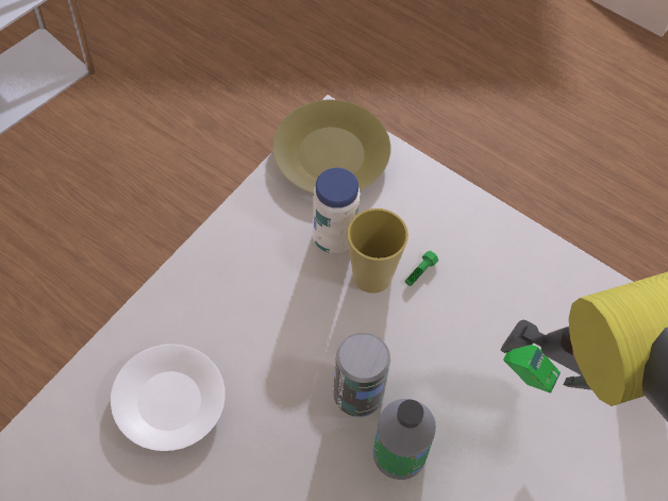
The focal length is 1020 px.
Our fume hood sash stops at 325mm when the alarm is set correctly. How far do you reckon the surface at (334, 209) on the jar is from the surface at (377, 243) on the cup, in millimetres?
approx 97mm
